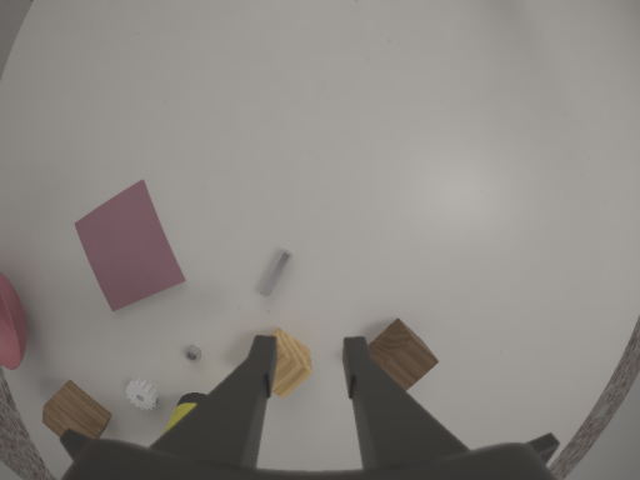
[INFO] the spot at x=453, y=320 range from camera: 22.1 cm
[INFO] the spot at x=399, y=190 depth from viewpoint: 19.8 cm
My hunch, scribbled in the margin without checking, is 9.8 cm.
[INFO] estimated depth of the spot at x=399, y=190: 19.8 cm
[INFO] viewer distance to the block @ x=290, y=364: 18.1 cm
